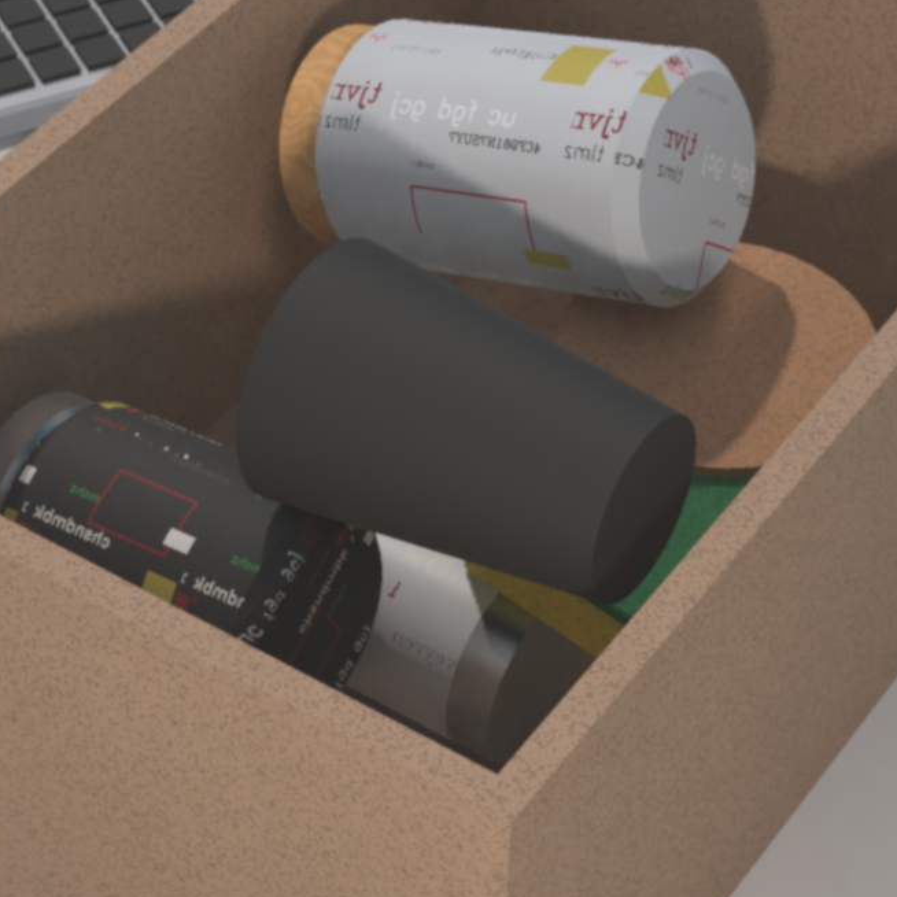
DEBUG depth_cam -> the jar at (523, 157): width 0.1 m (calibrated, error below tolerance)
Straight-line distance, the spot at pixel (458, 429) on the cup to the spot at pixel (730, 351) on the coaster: 0.21 m.
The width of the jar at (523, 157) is 0.1 m.
